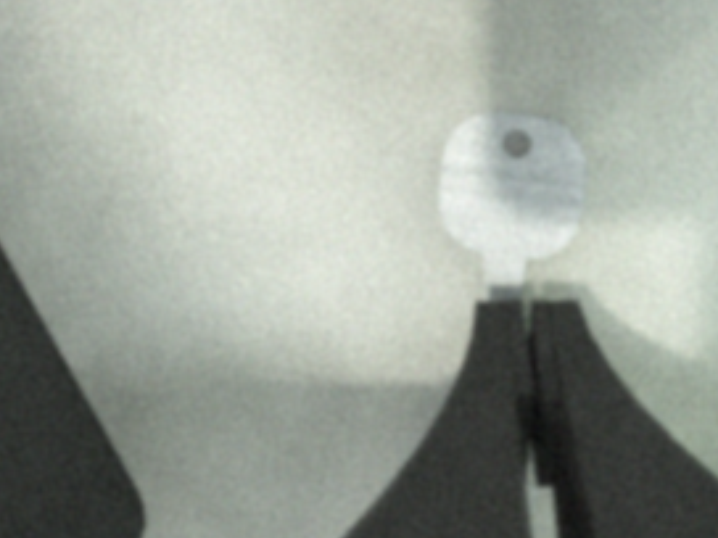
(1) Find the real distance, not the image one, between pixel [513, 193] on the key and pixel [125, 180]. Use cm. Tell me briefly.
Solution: Estimated: 6 cm.
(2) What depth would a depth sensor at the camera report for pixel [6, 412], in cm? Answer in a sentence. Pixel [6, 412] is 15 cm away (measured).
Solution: It's 15 cm, as stated.
